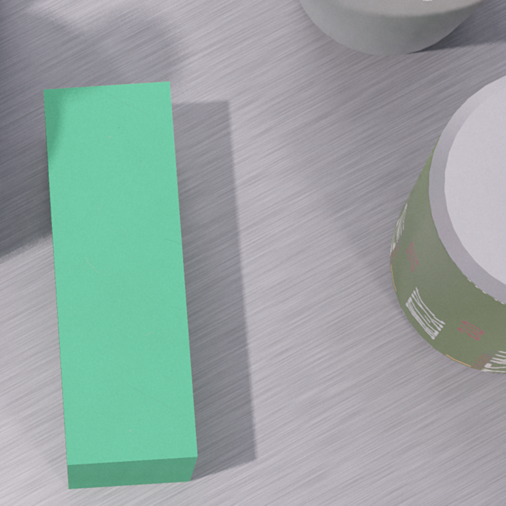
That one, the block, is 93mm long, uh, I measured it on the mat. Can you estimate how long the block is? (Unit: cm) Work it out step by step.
Actual size ≈ 9.3 cm (from the question)
No estimate is needed, so the answer is 9.3 cm.
